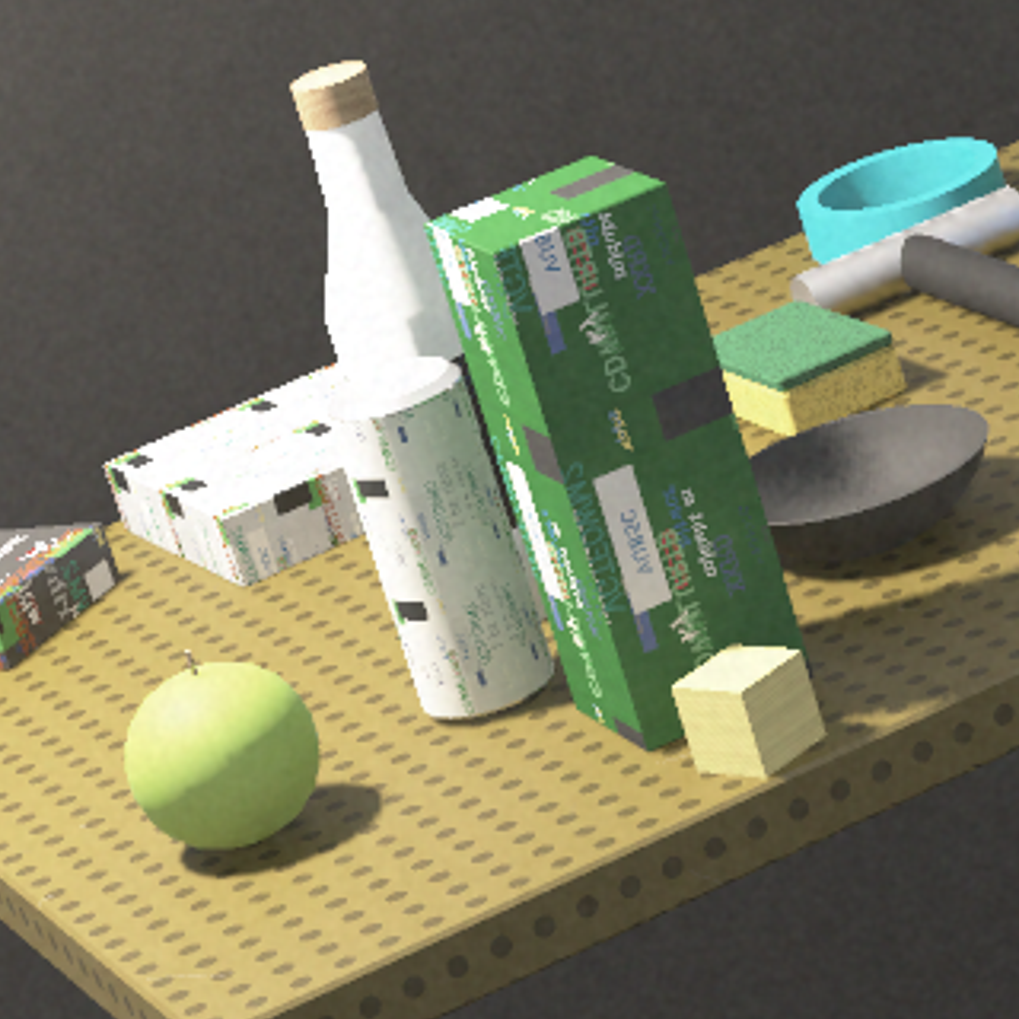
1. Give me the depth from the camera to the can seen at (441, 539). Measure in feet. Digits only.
6.9
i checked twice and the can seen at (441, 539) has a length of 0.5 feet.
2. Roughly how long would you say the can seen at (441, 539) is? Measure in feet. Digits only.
0.5
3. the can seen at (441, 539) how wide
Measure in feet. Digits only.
0.2
